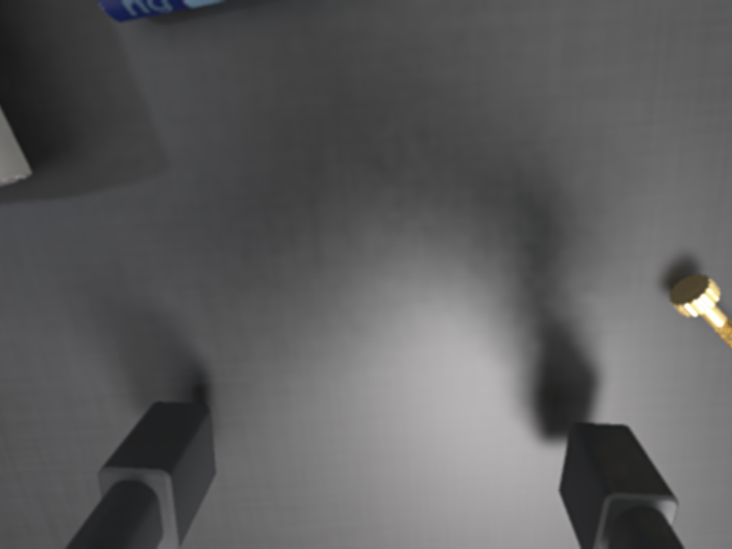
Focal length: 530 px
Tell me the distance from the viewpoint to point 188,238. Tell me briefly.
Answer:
About 90 millimetres from the camera.
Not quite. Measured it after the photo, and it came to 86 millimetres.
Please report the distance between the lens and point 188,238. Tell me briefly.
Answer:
86 millimetres, as you mentioned.
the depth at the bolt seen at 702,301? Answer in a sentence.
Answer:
That's 80 millimetres.
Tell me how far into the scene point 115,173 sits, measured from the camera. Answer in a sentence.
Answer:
The camera is 83 millimetres from point 115,173.
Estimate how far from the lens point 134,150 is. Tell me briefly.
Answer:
82 millimetres.
